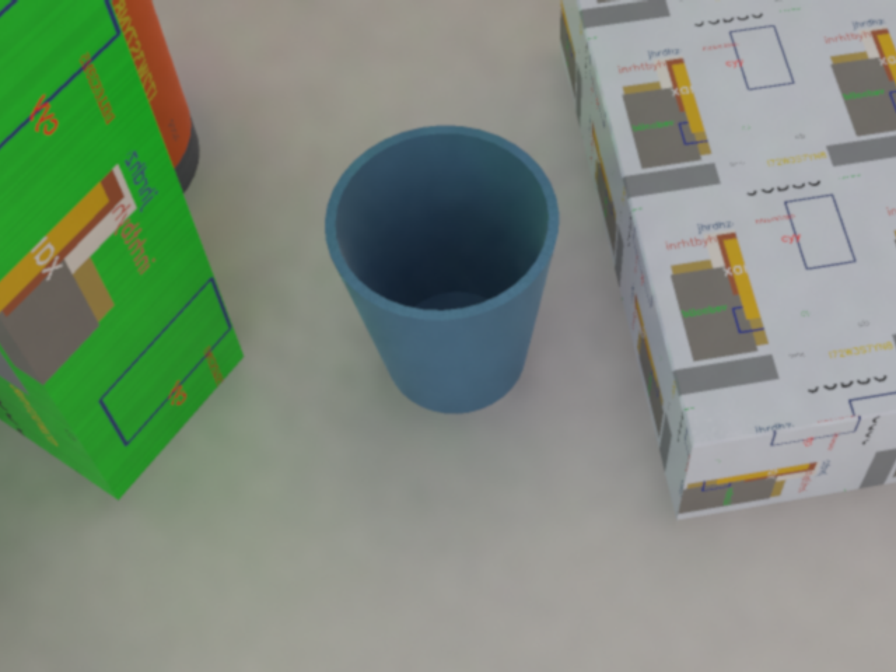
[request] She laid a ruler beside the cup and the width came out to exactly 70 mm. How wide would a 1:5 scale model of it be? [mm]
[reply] 14
